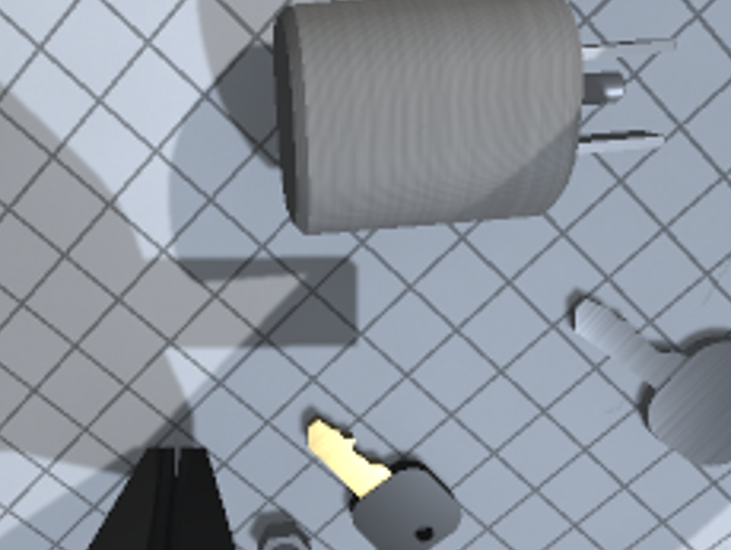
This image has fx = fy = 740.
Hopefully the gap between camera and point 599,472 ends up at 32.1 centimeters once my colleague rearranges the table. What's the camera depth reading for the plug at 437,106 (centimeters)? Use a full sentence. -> The plug at 437,106 has a depth from the camera of 9.7 centimeters.
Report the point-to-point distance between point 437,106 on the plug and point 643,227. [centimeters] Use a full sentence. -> In the real scene, point 437,106 on the plug and point 643,227 are separated by 6.6 centimeters, point to point.
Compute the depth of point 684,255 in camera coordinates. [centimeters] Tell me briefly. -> The distance from the camera to point 684,255 is 15.1 centimeters.
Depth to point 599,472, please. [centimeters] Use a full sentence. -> Seen from the camera, point 599,472 lies at a depth of 16.4 centimeters.
